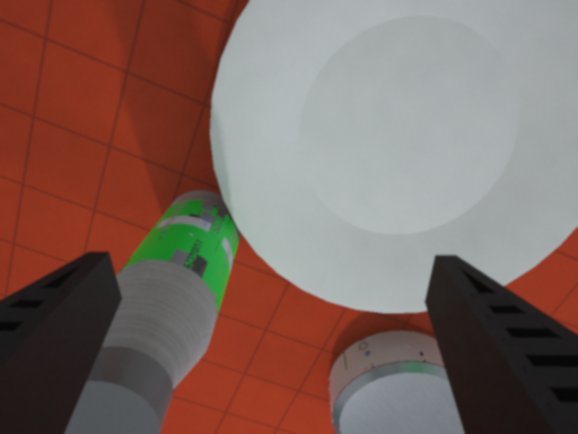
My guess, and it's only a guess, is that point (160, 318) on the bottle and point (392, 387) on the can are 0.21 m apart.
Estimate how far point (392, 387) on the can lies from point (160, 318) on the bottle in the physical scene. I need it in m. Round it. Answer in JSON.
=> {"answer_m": 0.15}
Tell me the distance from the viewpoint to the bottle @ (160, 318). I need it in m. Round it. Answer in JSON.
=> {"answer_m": 0.13}
